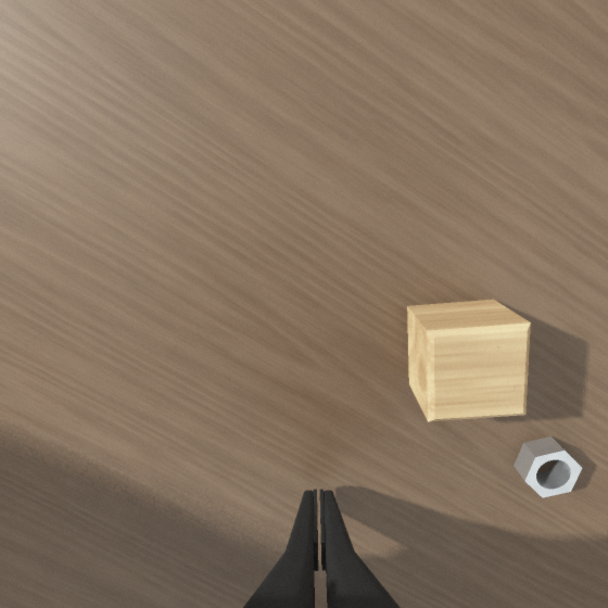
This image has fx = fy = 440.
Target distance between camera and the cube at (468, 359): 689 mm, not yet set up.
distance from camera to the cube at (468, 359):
90 mm
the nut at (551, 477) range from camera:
118 mm
